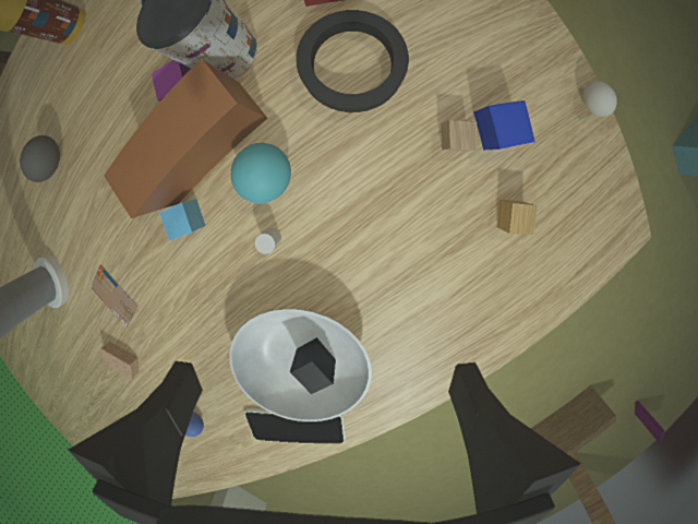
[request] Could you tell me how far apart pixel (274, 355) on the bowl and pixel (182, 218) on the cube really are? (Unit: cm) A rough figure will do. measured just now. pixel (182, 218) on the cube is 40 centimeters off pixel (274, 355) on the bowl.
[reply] 40 centimeters
